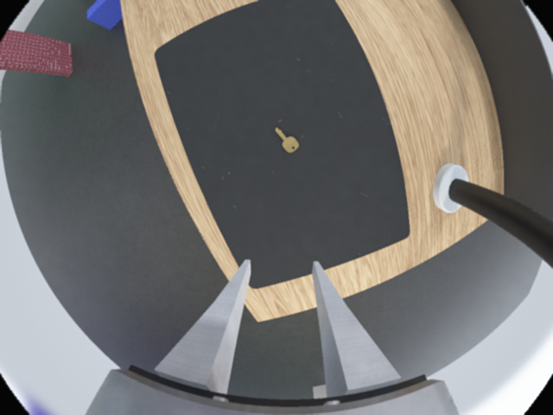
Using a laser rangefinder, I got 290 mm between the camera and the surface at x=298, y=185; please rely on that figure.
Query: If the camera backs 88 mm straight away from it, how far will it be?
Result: 378 mm.
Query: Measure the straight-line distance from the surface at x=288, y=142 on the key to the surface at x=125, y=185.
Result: 1283 mm.
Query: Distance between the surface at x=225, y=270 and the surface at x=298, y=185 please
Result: 198 mm.
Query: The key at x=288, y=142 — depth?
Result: 268 mm.
